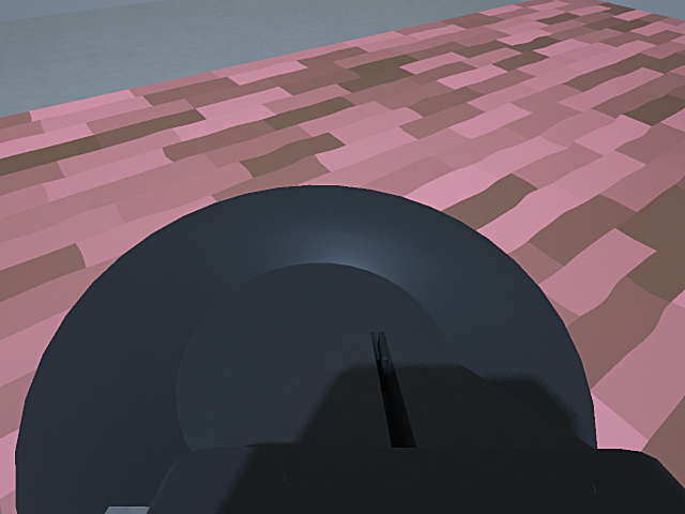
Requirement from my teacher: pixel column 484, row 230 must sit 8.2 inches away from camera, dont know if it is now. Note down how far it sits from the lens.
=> ~7.8 inches.
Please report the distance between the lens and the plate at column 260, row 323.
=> ~5.9 inches.
